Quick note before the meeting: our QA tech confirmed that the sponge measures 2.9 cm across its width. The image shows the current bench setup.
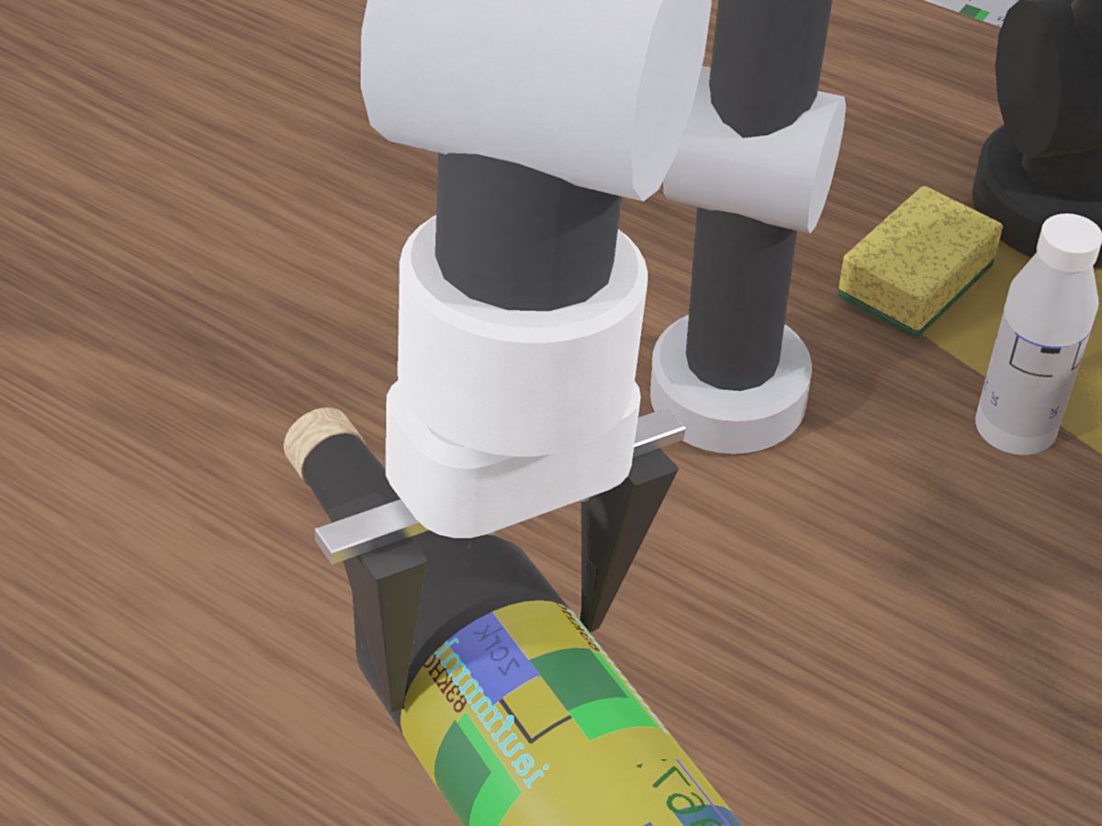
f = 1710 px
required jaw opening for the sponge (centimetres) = 2.9
